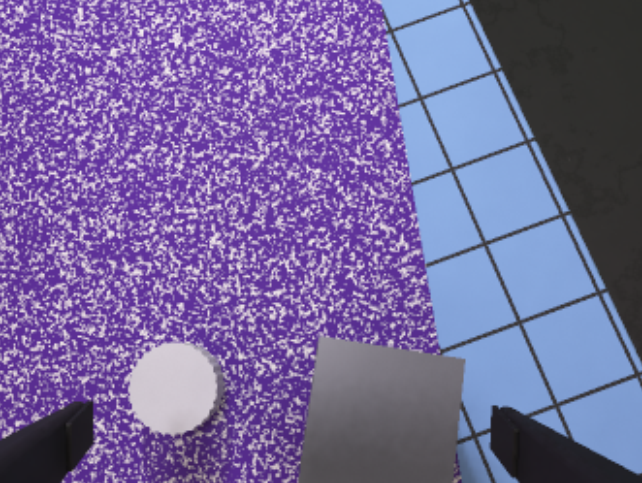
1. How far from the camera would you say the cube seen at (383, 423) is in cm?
22.6 centimeters
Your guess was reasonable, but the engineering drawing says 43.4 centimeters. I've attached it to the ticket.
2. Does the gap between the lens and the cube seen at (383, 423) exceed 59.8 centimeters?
no
